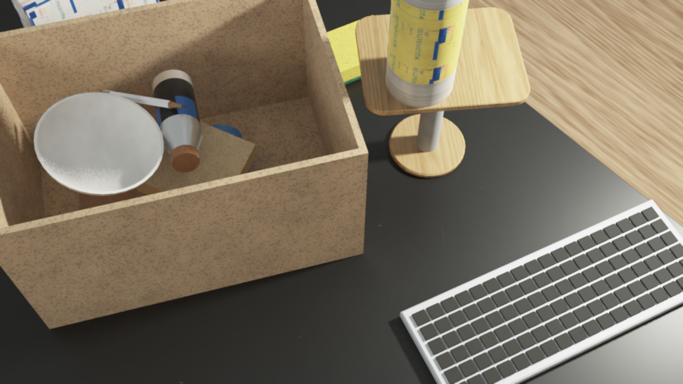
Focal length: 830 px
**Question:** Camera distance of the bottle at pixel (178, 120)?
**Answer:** Roughly 91.2 cm.

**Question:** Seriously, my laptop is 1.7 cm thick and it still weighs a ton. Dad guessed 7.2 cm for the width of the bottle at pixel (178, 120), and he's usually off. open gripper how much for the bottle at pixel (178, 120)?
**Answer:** Roughly 4.5 cm.

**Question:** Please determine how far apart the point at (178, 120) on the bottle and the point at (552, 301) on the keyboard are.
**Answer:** Roughly 47.7 cm.

